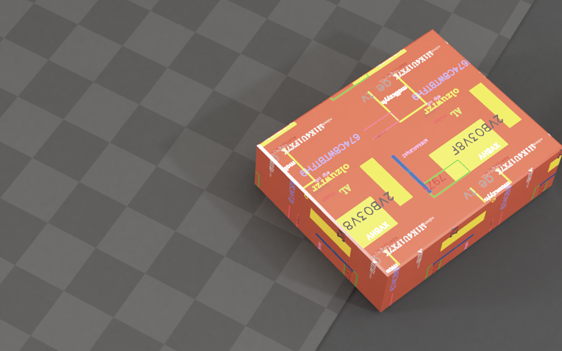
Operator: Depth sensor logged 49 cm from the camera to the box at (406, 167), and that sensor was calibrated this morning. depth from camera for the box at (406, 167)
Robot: The box at (406, 167) has a depth from the camera of 49 cm.
